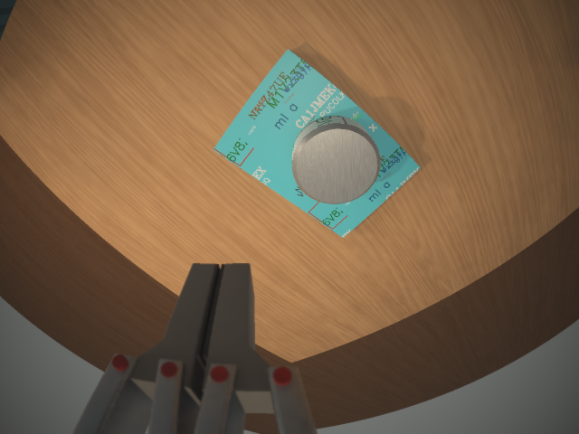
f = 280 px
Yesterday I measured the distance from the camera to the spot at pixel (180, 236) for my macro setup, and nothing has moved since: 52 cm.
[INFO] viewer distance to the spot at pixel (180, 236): 52 cm.
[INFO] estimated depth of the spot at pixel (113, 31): 30 cm.
